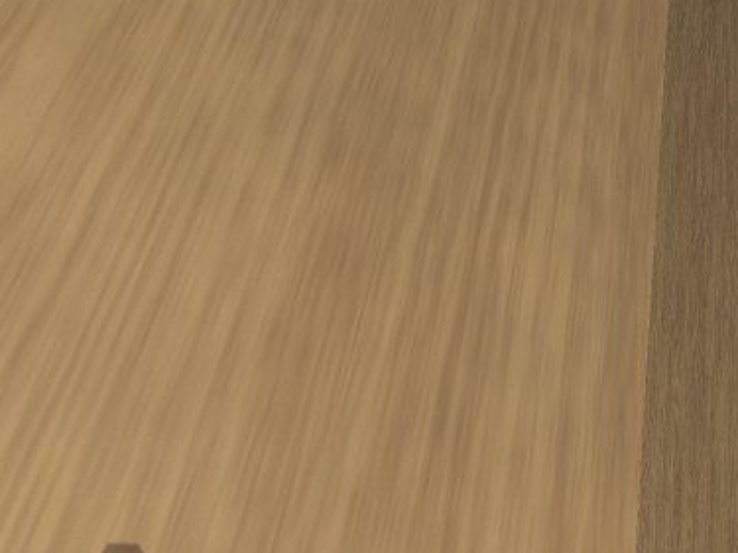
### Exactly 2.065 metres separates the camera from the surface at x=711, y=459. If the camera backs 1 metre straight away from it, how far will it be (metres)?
3.065 metres

